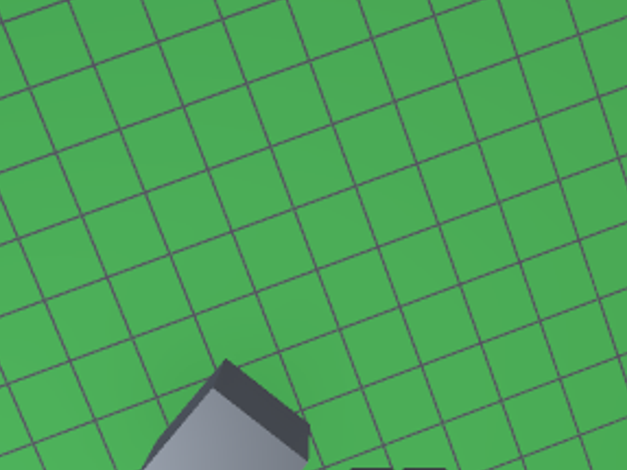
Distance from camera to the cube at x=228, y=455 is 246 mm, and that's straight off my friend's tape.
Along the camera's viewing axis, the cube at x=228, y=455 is 246 mm out.
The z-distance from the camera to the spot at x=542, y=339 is 274 mm.
